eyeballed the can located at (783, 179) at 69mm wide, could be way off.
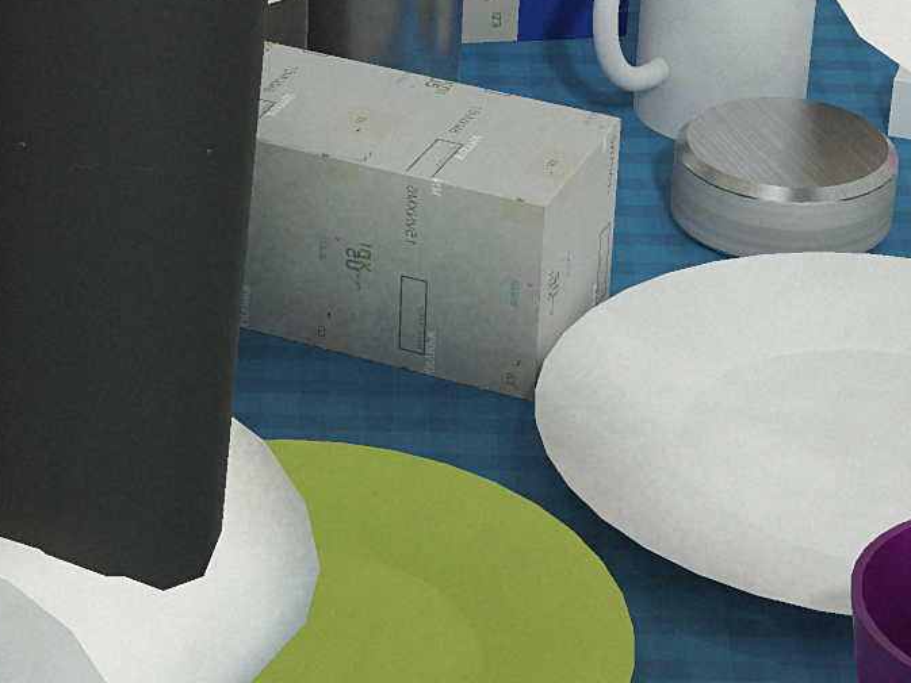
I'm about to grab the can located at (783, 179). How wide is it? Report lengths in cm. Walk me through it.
Depth ≈ 117.3 cm
Opposite edges: (673, 180), (896, 171)
Size in pixels = √((896 - 673)² + (180 - 171)²) = 223 px
Focal length ≈ 3100 px
Real size = depth × size in pixels / focal length = 117.3 × 223 / 3100 = 8.4 cm
